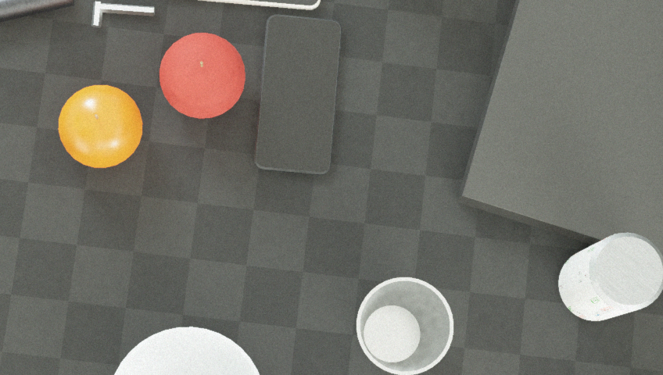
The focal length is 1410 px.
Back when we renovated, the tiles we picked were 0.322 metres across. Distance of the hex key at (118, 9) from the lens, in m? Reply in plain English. It's roughly 1.311 metres from the lens.
